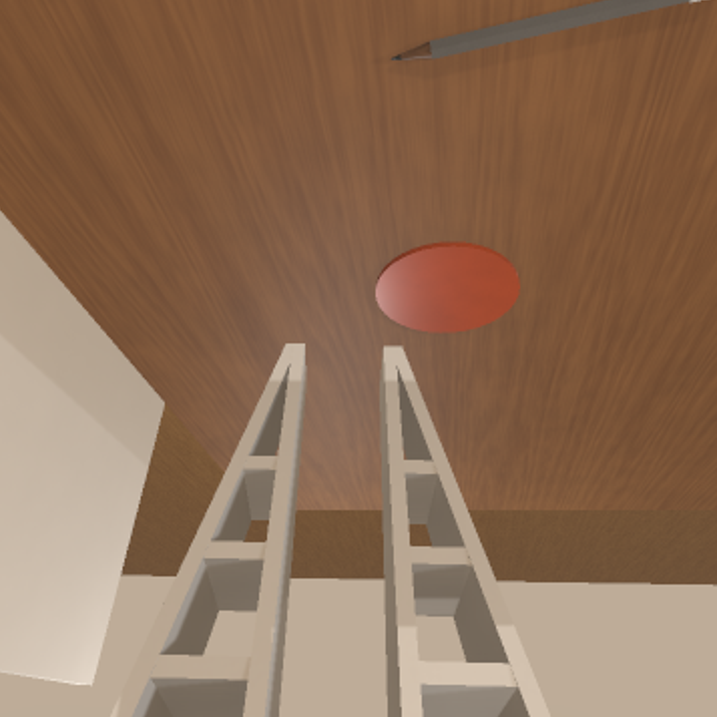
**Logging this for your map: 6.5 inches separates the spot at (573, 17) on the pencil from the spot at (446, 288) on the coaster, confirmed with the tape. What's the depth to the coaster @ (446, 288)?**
13.3 inches

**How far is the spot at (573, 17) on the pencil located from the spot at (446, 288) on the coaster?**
6.5 inches

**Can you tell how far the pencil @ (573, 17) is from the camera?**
7.7 inches

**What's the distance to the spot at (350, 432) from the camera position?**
20.7 inches

